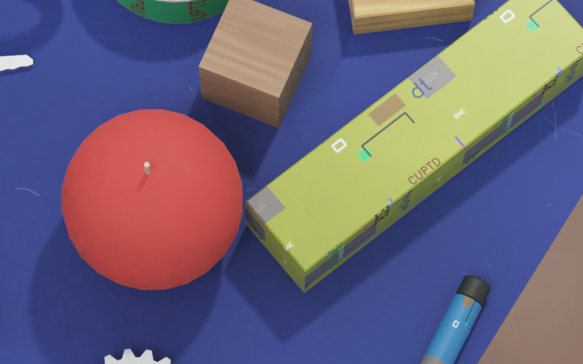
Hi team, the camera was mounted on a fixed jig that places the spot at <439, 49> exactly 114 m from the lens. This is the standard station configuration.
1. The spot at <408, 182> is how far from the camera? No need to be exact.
Around 108 cm.
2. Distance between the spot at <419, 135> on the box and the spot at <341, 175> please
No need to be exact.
approx 4 cm
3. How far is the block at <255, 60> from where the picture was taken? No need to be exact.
Approximately 109 cm.
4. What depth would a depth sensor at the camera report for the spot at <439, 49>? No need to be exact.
114 m can't be right. It looks like about 114 cm.
